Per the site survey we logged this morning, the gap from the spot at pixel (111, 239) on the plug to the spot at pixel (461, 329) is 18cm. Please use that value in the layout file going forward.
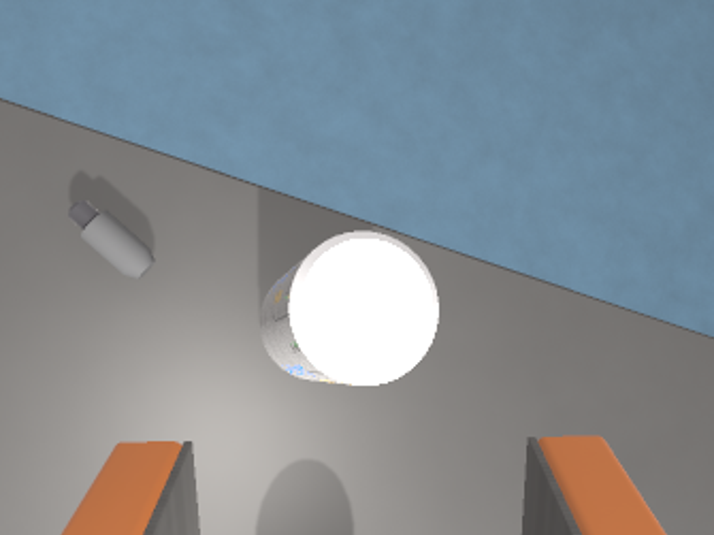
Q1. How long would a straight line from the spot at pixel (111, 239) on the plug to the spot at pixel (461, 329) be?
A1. 18cm.

